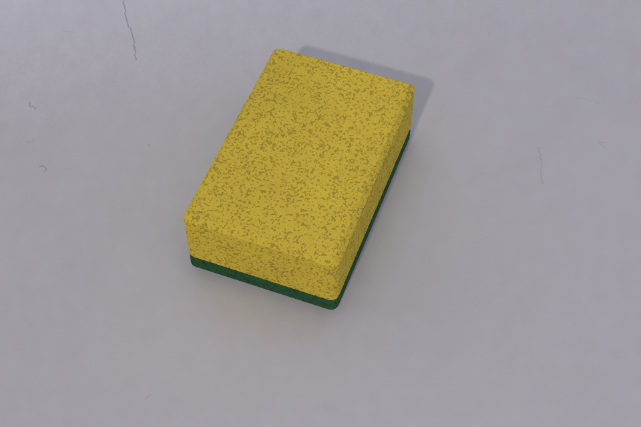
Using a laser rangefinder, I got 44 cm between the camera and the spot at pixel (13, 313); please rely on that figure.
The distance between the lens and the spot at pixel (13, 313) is 44 cm.
